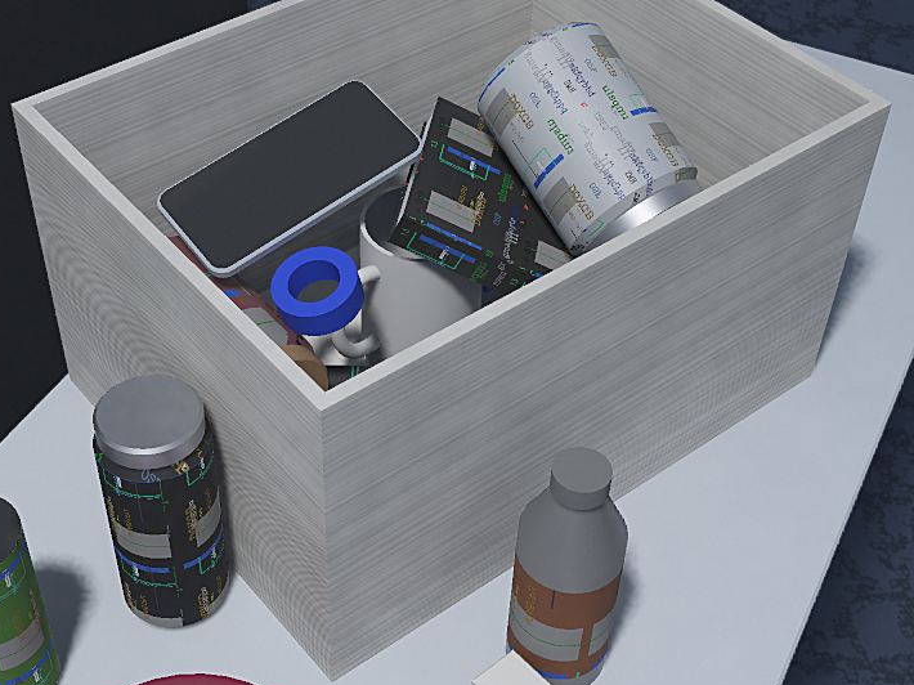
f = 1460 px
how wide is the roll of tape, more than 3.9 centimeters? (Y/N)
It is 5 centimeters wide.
Y.
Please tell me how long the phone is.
15.5 centimeters.
